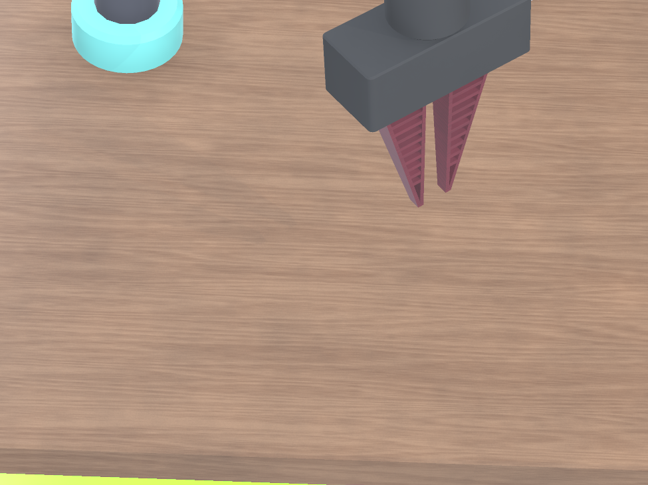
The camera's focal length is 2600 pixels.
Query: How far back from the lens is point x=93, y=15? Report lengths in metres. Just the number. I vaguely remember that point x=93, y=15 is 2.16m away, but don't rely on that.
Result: 1.78
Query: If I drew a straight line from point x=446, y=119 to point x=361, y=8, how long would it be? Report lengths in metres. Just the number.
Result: 0.31
